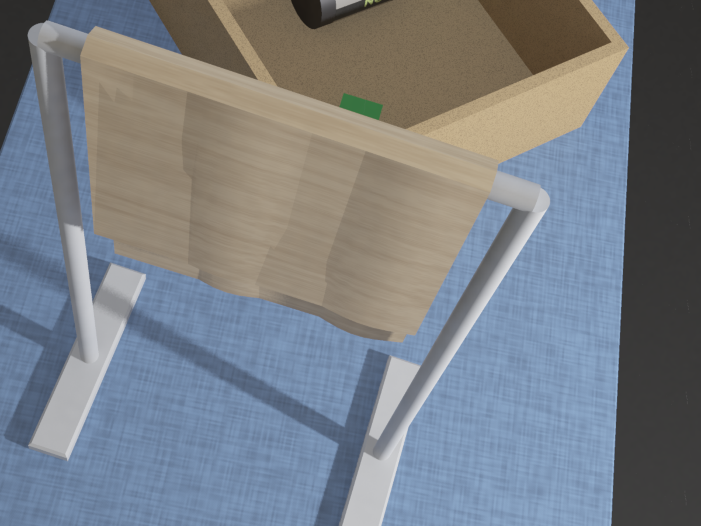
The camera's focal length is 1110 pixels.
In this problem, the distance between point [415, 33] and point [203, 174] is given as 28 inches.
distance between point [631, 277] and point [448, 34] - 48 inches
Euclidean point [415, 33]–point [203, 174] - 28 inches
